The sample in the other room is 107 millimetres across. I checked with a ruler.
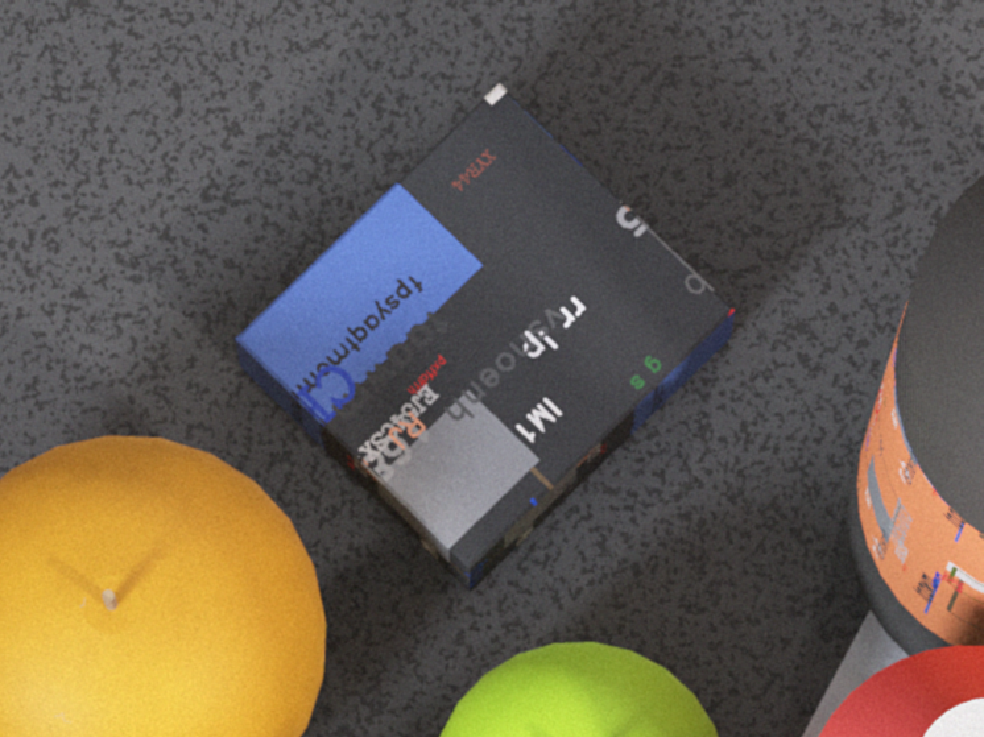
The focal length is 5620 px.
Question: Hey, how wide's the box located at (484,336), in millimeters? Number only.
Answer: 82

